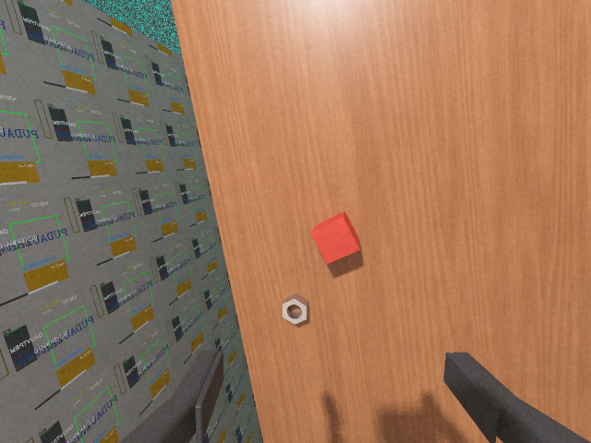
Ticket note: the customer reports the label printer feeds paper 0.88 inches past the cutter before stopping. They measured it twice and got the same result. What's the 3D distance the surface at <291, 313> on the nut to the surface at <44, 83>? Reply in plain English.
Approximately 24.2 inches.
